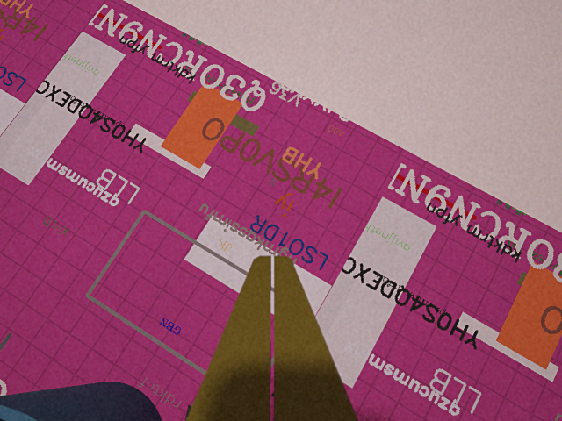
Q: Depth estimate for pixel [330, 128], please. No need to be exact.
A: I'd say 0.22 m.
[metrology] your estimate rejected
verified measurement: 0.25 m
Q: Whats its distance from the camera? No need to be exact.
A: 0.25 m from the camera.
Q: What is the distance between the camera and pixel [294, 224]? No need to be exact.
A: The camera is 0.24 m from pixel [294, 224].
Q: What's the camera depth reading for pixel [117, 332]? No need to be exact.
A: 0.22 m.
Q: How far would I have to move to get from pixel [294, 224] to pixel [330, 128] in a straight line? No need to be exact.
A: Straight line: 0.06 m.
